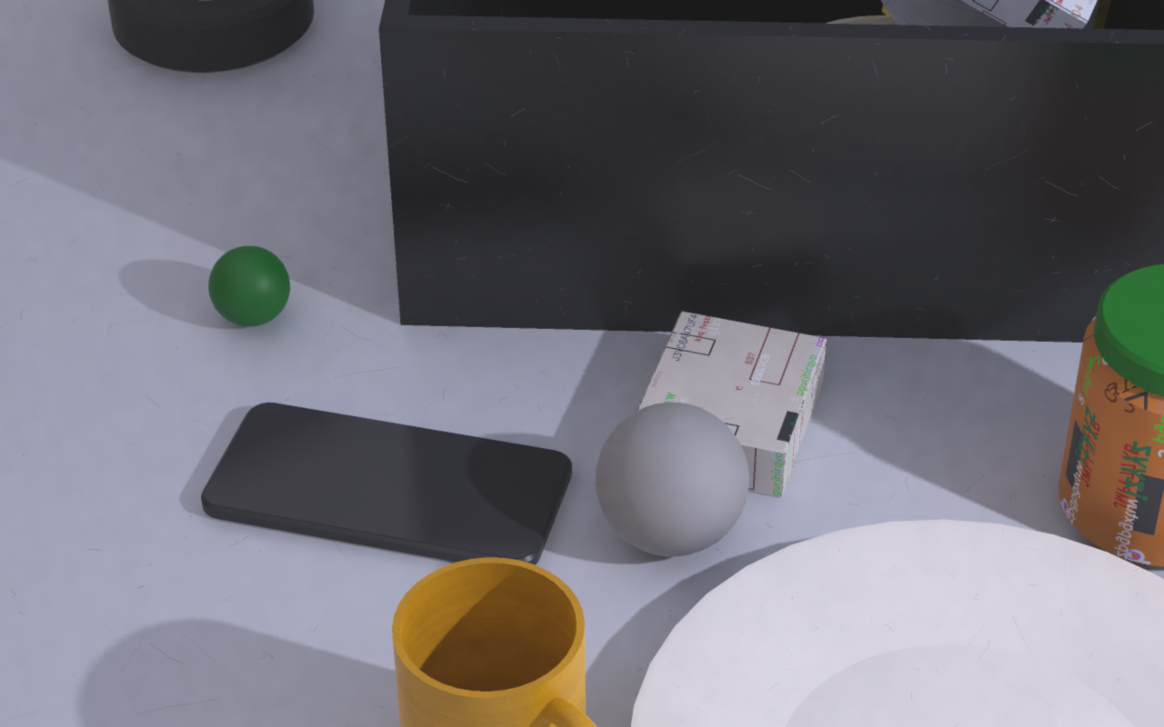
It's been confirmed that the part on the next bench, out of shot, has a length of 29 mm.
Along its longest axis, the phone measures 157 mm.
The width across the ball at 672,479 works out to 65 mm.
